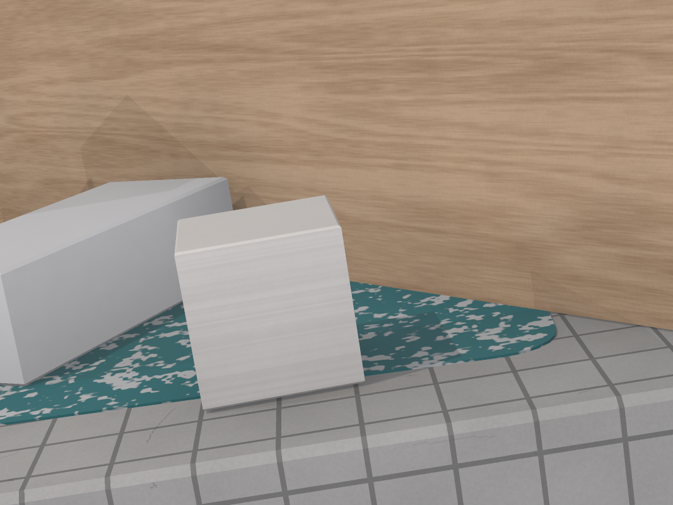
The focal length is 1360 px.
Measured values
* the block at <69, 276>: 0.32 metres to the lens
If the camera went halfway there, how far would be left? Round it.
0.16 metres
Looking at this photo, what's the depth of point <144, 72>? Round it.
0.4 metres
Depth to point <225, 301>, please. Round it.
0.27 metres
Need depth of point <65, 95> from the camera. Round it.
0.44 metres
